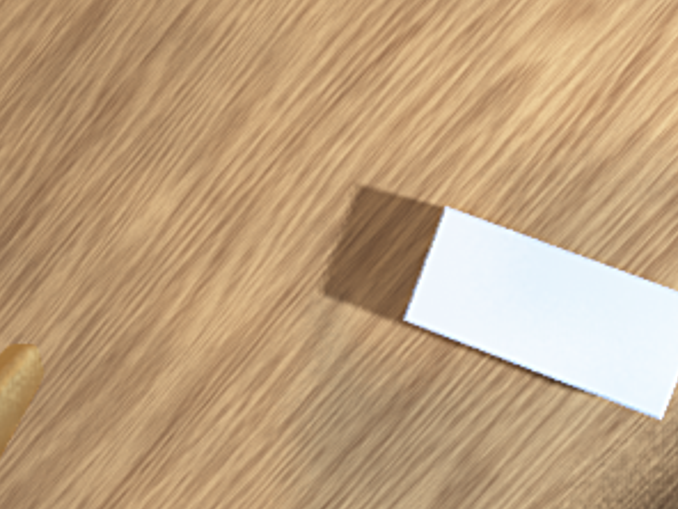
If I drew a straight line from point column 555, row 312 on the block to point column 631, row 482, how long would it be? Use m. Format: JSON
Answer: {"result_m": 0.056}
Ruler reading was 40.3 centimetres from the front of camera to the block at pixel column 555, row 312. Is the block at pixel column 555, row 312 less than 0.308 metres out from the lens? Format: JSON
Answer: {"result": false}
